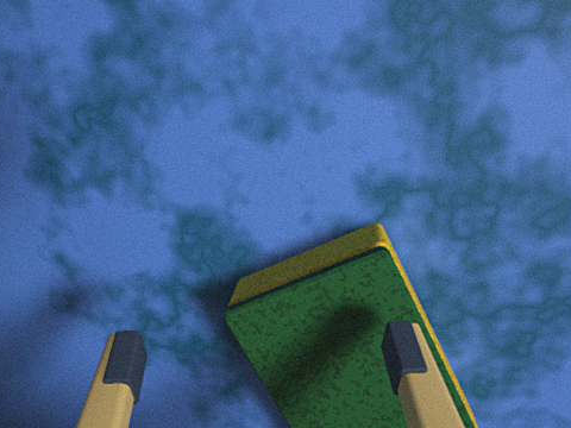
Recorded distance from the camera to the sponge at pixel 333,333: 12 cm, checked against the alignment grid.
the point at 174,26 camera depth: 12 cm
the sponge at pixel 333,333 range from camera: 12 cm
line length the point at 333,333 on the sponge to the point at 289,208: 4 cm
